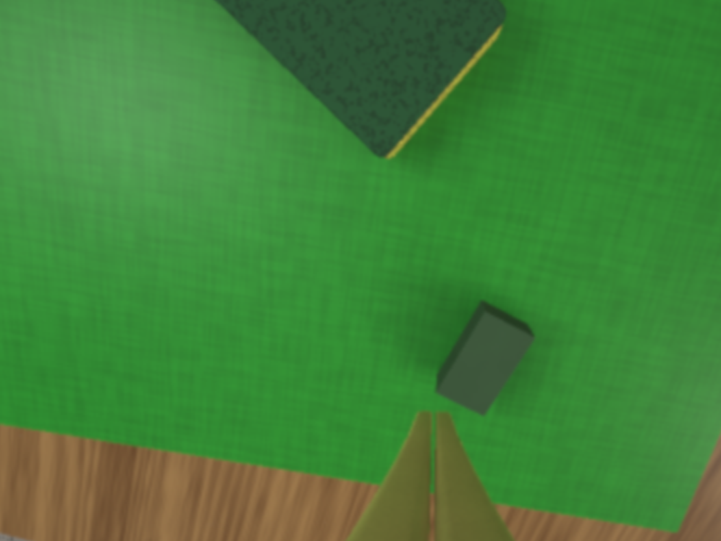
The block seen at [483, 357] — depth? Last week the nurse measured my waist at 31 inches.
7.9 inches
